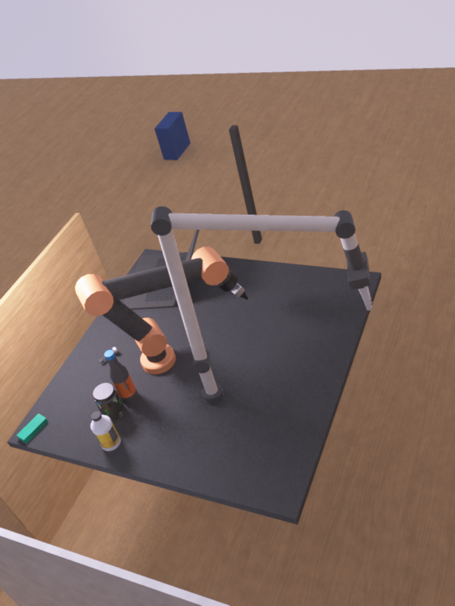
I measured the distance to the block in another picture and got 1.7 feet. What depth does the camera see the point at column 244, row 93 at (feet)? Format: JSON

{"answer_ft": 19.4}

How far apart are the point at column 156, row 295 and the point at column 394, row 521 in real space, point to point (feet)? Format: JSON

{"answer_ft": 4.5}

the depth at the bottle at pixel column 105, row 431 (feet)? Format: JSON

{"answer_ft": 6.6}

